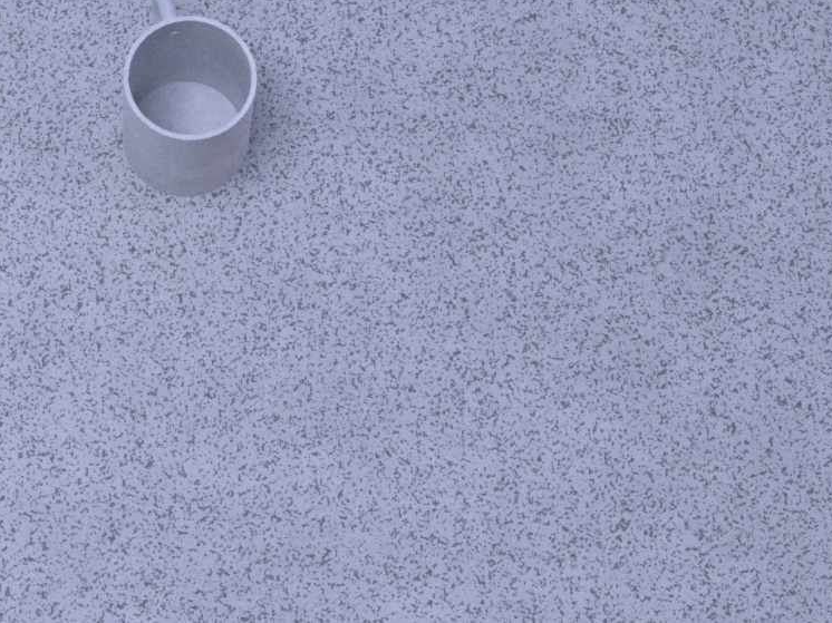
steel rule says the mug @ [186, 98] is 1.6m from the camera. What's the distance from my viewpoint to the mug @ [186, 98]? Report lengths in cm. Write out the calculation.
Depth = 160.0 cm (your figure)
There's nothing to calculate: the depth is 160.0 cm.
